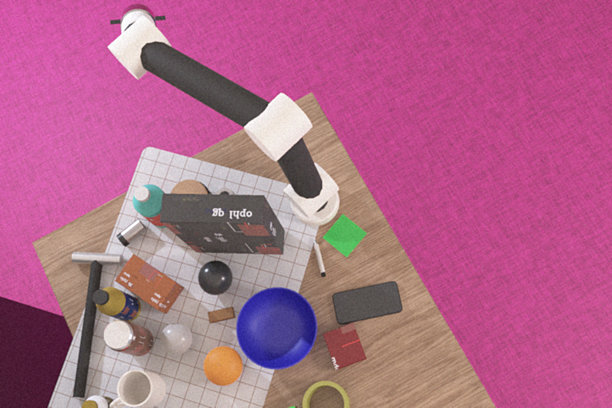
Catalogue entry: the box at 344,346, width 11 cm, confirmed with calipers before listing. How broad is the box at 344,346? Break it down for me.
Physical size ≈ 11.0 cm, as given
No estimate is needed, so the answer is 11.0 cm.
